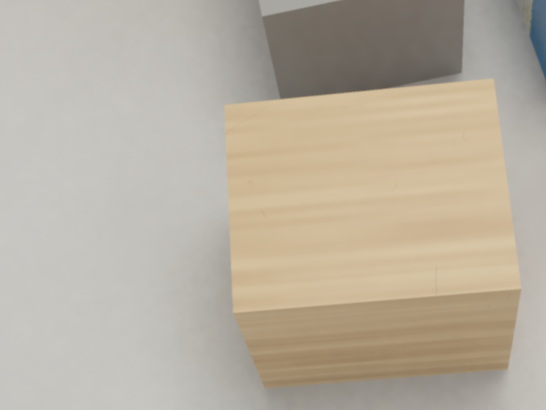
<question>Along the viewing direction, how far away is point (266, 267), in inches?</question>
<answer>Around 11 in.</answer>
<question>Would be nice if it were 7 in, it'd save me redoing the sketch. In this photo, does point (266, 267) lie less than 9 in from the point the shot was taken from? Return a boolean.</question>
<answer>False</answer>
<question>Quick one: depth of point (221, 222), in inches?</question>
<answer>Around 14 in.</answer>
